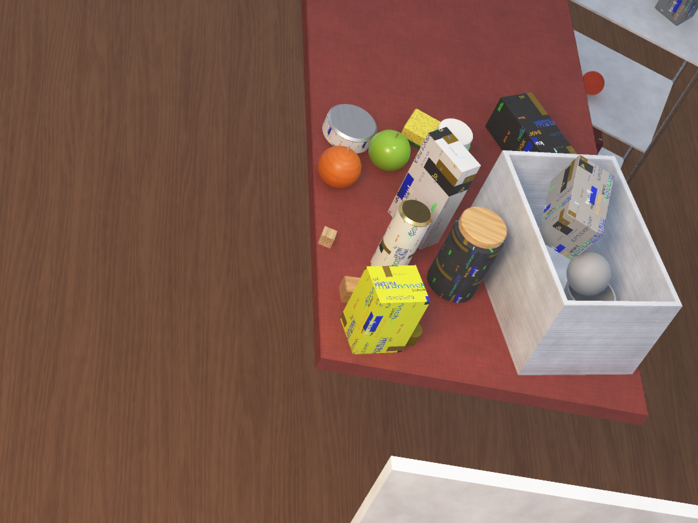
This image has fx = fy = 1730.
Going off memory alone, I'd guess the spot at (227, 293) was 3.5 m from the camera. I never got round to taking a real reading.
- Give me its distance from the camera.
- roughly 3.72 m
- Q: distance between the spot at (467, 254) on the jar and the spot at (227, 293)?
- roughly 1.24 m
